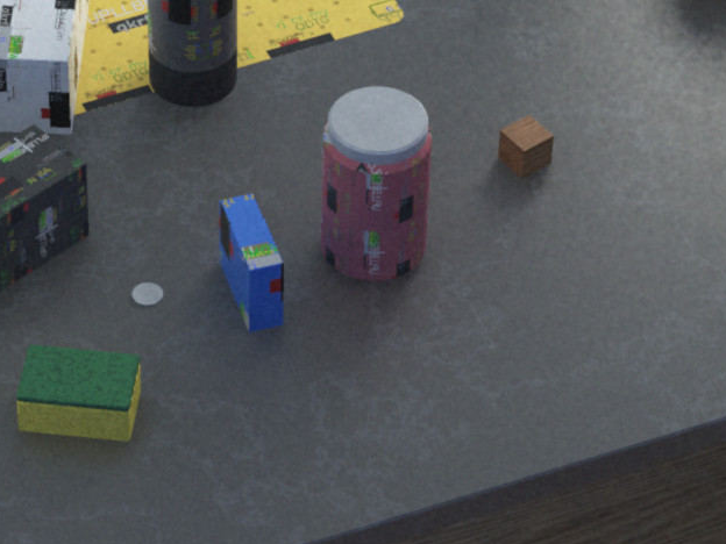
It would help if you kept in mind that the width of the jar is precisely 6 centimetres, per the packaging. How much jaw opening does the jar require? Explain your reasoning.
Physical size = 6.0 cm (as stated)
No estimate is needed, so the answer is 6.0 cm.
